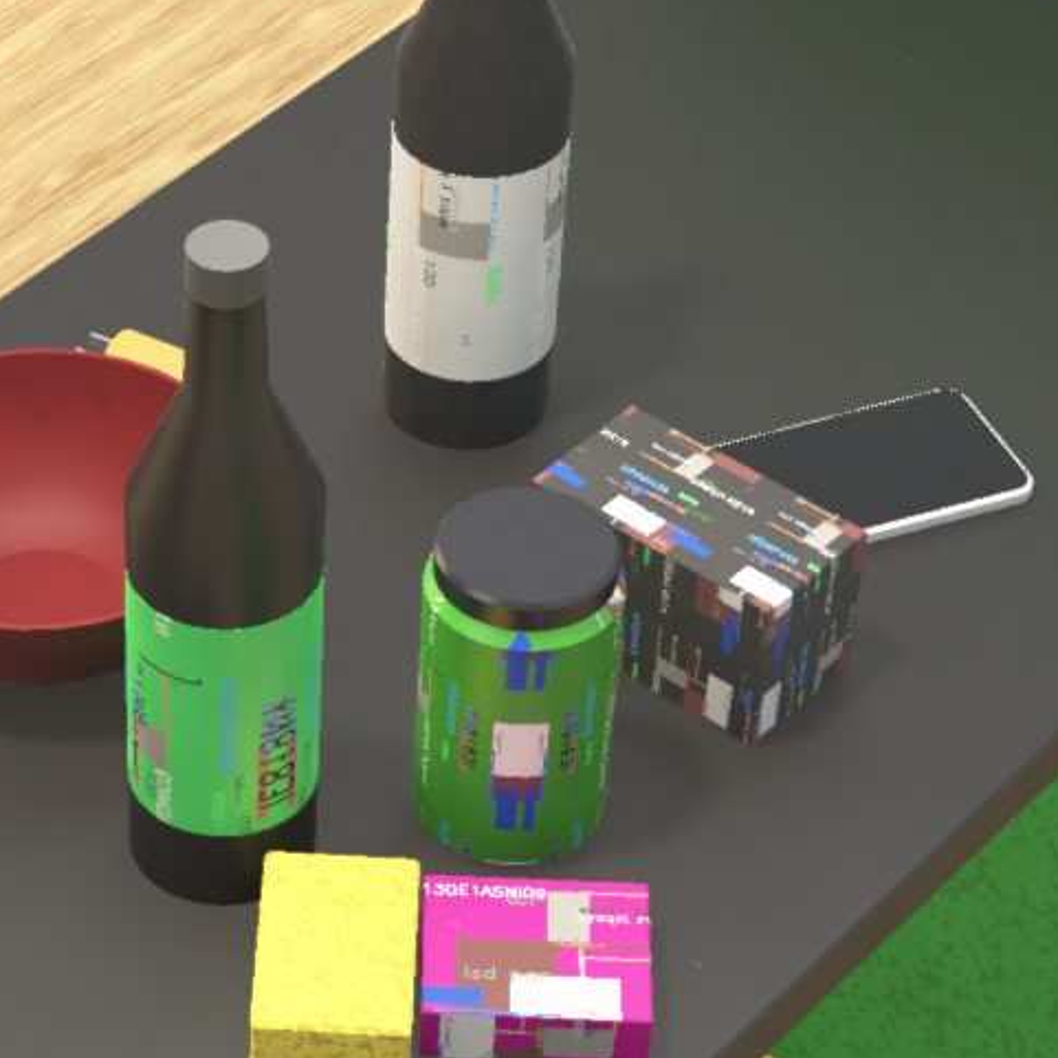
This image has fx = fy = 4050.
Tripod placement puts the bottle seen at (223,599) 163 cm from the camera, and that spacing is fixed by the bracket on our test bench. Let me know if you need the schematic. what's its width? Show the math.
Depth = 163.0 cm (from the question)
Edge pixels: (126, 563), (324, 563)
Size in pixels = 324 - 126 = 198 px
Physical size = depth * size in pixels / focal length = 163.0 * 198 / 4050 = 8.0 cm
